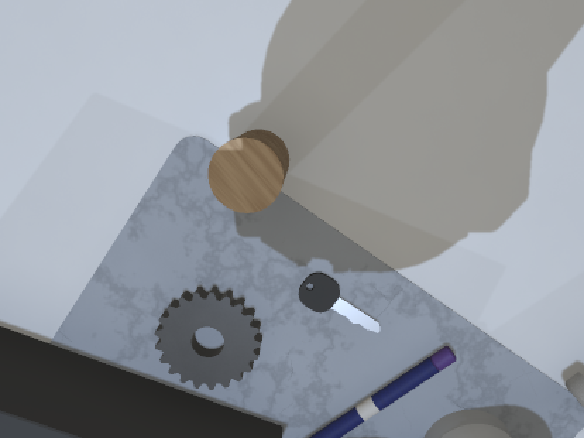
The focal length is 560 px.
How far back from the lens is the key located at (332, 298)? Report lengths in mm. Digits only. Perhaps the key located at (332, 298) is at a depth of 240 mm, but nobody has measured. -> 298
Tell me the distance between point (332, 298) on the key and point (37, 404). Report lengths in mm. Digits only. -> 148
